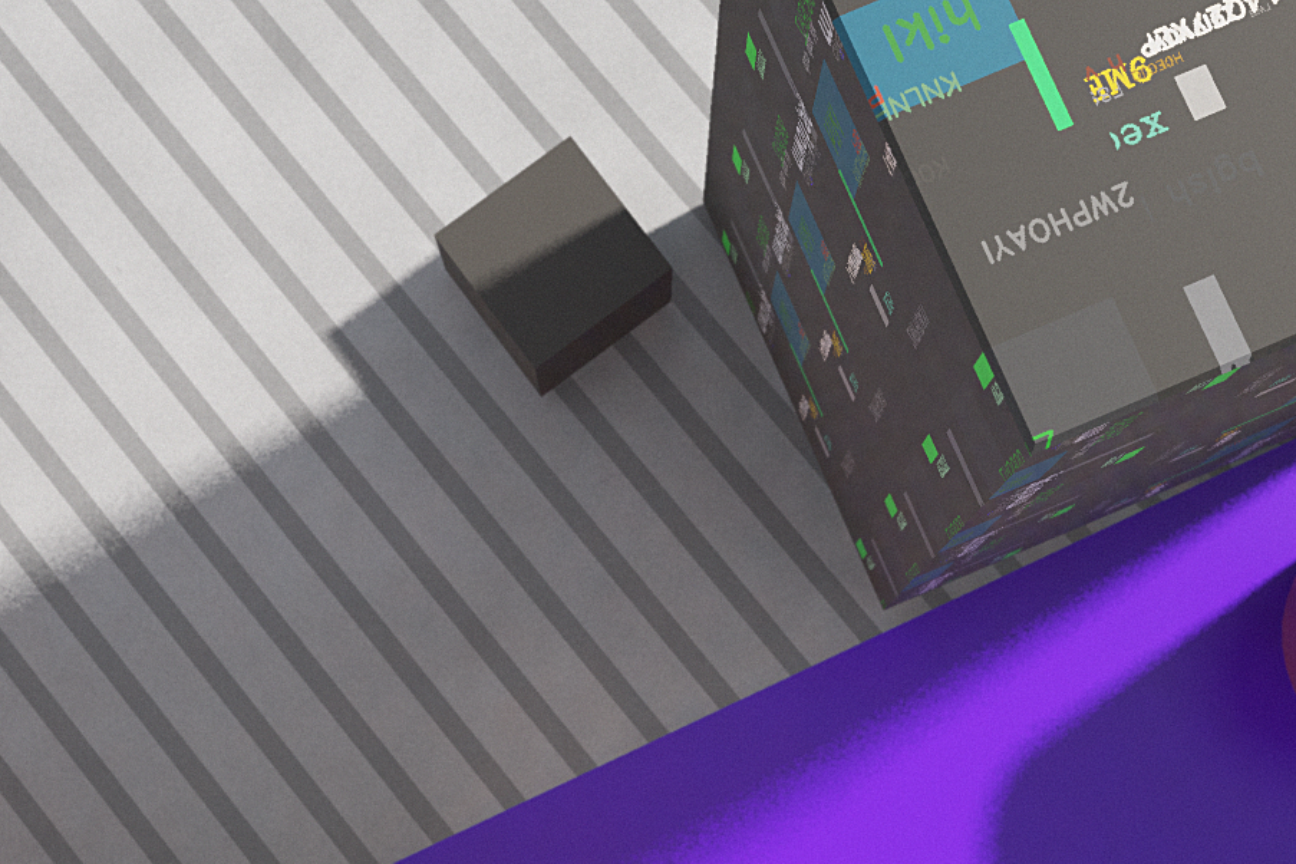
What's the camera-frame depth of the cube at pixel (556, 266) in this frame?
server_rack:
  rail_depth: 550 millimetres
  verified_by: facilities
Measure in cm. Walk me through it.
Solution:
True span ≈ 2.8 cm
Opposite edges: (484, 319), (627, 211)
Apparent span = sqrt((627 - 484)^2 + (319 - 211)^2) = 179 px
Focal length ≈ 2760 px
Depth = focal length * true span / apparent span = 2760 * 2.8 / 179 = 43.2 cm
